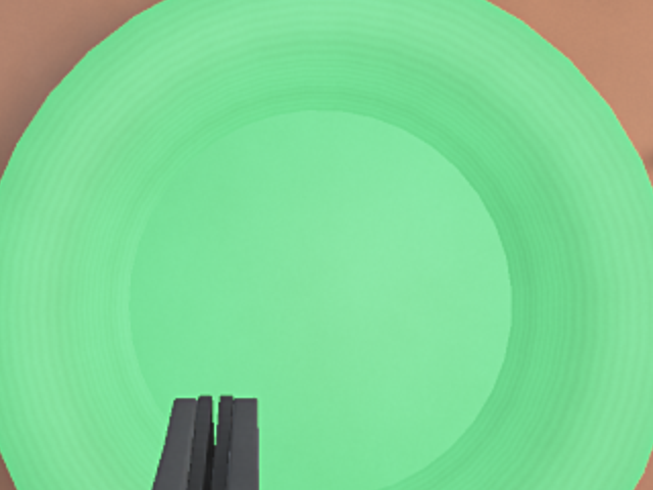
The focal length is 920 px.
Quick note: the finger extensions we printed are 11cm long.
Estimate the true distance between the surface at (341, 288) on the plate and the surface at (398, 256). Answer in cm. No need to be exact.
2cm.
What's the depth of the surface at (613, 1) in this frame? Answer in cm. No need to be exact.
27cm.
